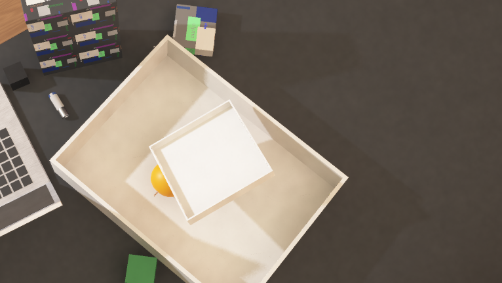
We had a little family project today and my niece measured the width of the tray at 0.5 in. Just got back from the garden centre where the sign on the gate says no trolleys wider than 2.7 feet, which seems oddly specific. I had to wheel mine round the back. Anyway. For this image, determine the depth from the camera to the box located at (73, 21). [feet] 4.5 feet
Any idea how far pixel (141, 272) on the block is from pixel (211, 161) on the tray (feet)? 0.7 feet
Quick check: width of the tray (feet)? About 0.5 feet, going by the photo. Is 0.5 in a typo?
